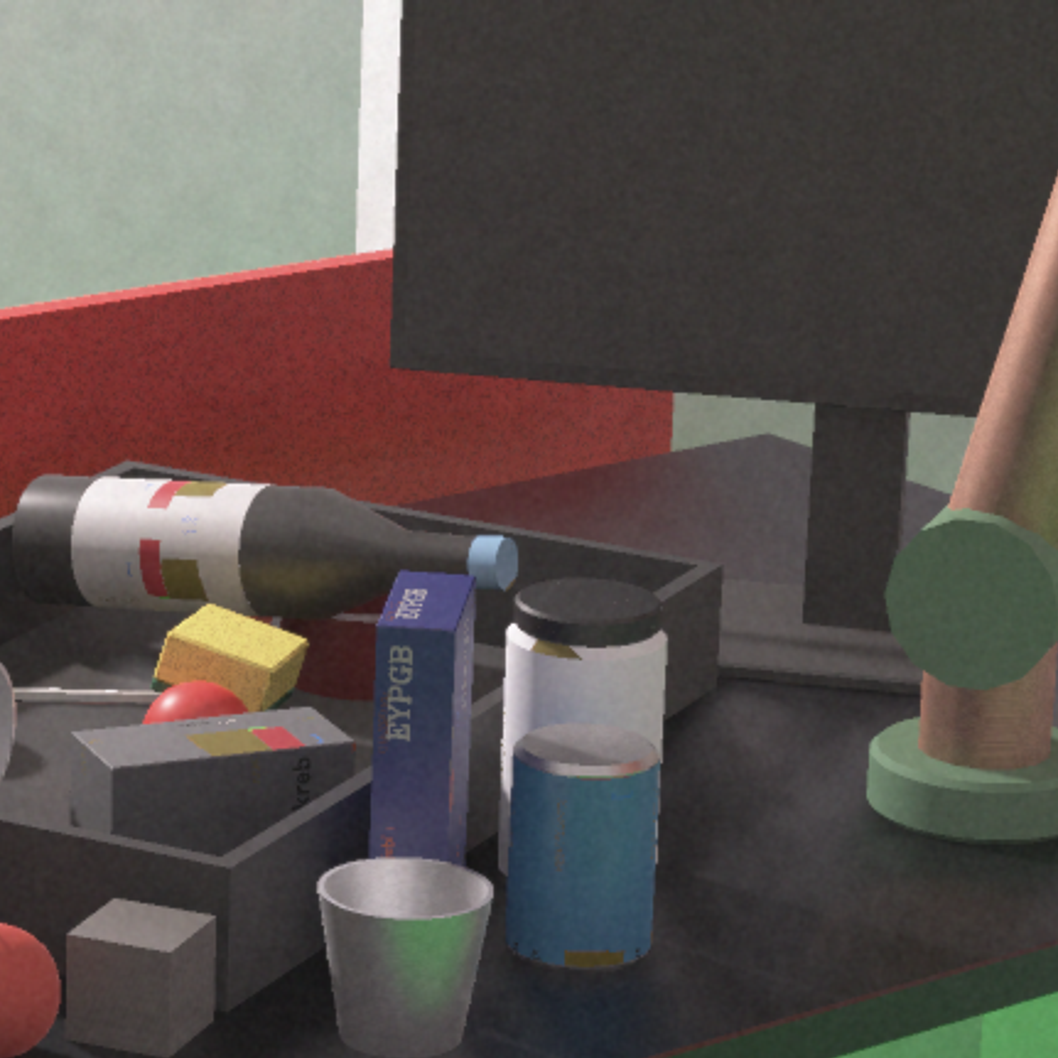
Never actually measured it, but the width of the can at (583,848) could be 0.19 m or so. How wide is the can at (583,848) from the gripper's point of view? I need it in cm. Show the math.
Distance ≈ 260.8 cm
Endpoints: (508, 845), (653, 850)
Size in the image = √((653 - 508)² + (850 - 845)²) = 145 px
Focal length ≈ 5210 px
Actual size = distance · size in the image / focal length = 260.8 · 145 / 5210 = 7.3 cm
